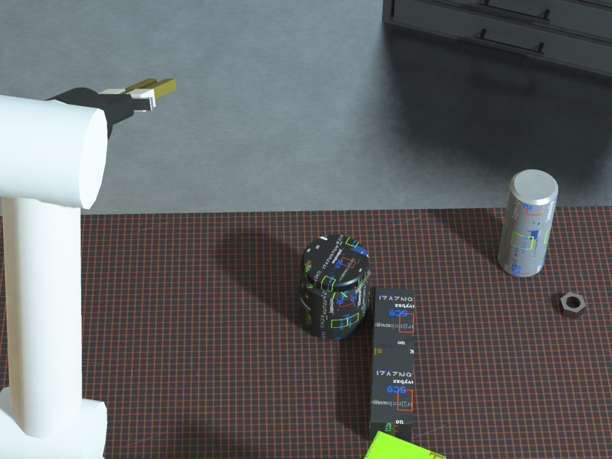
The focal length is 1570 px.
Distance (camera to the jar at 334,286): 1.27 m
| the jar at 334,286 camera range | 1.27 m. |
